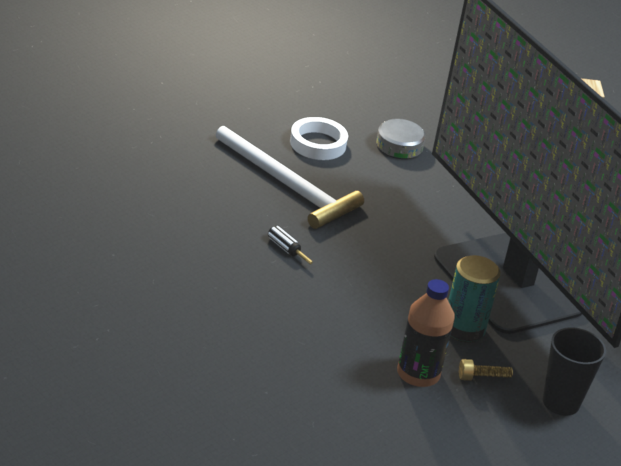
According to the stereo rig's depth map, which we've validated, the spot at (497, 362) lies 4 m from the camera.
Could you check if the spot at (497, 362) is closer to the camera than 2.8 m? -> no
